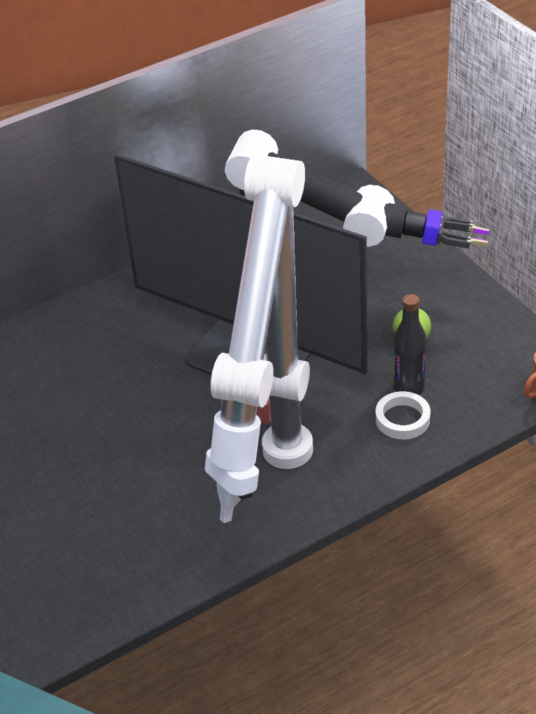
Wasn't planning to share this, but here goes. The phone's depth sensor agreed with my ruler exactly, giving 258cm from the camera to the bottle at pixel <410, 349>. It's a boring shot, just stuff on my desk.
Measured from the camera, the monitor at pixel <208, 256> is 264cm away.
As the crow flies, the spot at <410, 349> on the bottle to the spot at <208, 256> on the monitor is 43cm.
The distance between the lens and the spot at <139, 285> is 282cm.
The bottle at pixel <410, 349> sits 258cm from the camera.
